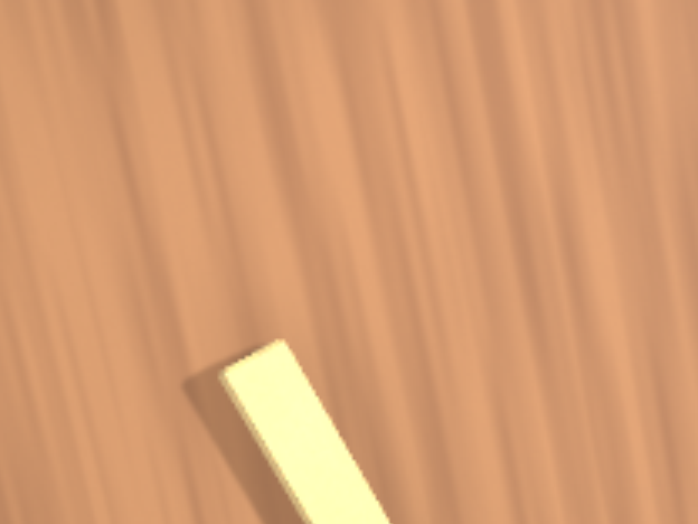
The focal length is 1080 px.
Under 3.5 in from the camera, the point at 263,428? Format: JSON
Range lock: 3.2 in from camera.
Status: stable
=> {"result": true}
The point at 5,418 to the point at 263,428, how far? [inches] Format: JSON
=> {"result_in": 0.9}
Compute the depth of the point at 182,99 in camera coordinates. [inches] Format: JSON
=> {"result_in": 3.4}
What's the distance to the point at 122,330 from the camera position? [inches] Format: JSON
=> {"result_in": 3.5}
